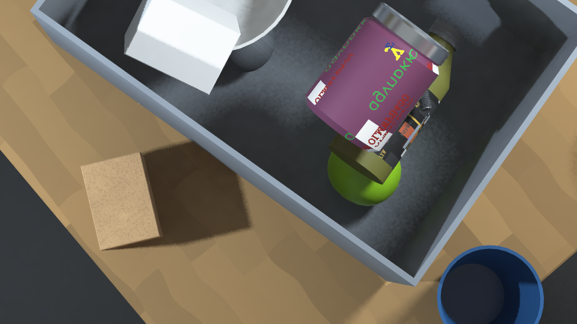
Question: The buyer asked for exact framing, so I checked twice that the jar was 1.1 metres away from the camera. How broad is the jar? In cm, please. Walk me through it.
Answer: Distance ≈ 110.0 cm, as given
Edge pixels: (336, 131), (416, 26)
Size in the image = √((416 - 336)² + (131 - 26)²) = 132 px
Focal length ≈ 1760 px
Physical size = distance · size in the image / focal length = 110.0 · 132 / 1760 = 8.2 cm
